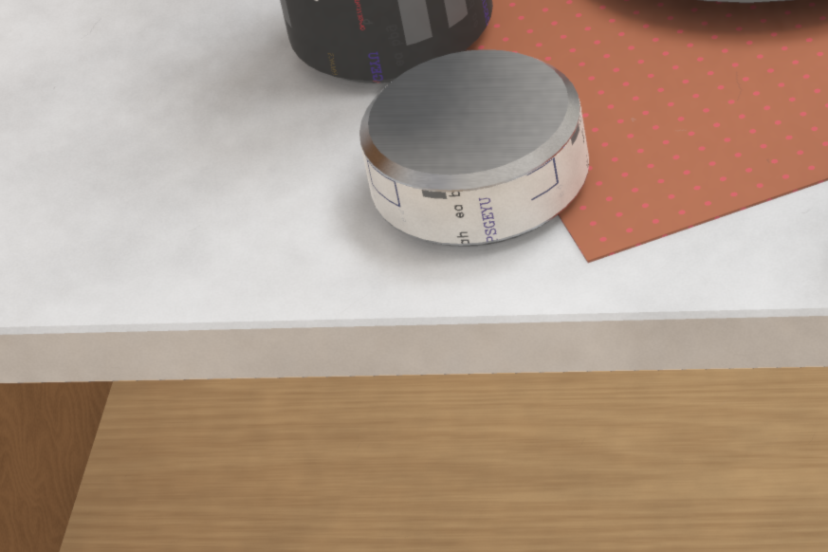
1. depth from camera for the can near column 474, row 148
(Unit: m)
~1.26 metres.
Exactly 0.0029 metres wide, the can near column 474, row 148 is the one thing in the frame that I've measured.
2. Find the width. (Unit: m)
0.0029 metres can't be right. It looks like about 0.08 metres.
